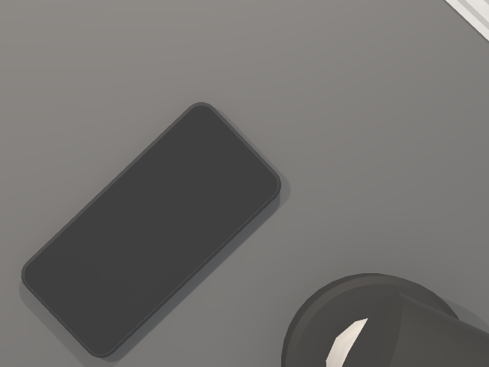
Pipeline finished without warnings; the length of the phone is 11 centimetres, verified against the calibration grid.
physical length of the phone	11 centimetres
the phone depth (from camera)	38.6 centimetres
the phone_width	5.3 centimetres
